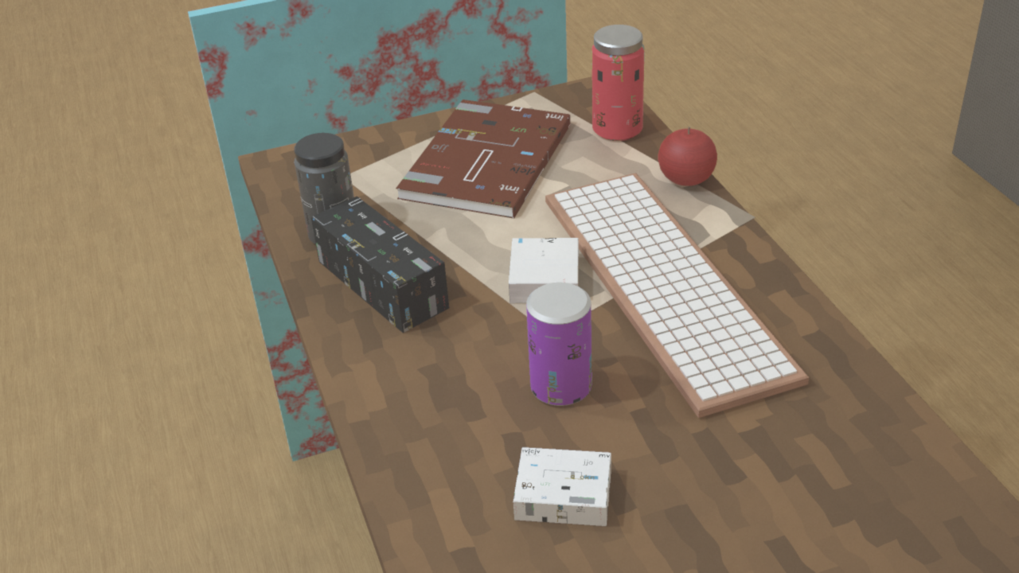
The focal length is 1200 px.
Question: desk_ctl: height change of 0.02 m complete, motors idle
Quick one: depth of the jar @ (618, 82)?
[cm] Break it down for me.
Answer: True span ≈ 6.9 cm
Endpoints: (592, 82), (643, 82)
Span in pixels = 643 − 592 = 51 px
Depth = focal length × true span ÷ span in pixels = 1200 × 6.9 ÷ 51 = 162.4 cm
